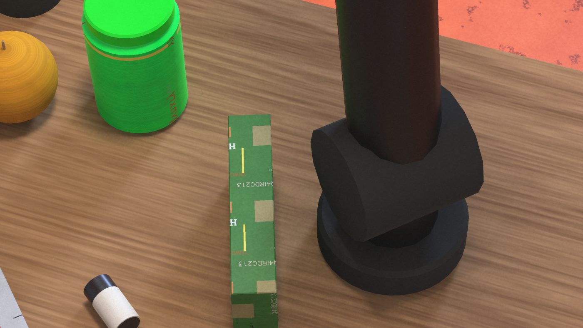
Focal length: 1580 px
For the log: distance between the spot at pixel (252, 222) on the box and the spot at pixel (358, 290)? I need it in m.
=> 0.125 m.
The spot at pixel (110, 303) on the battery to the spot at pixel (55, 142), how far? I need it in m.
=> 0.2 m.
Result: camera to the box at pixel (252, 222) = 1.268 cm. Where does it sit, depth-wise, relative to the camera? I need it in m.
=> It looks closer to 1.268 m, so I'd double-check that 1.268 cm.
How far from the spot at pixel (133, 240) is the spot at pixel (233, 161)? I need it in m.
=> 0.128 m.
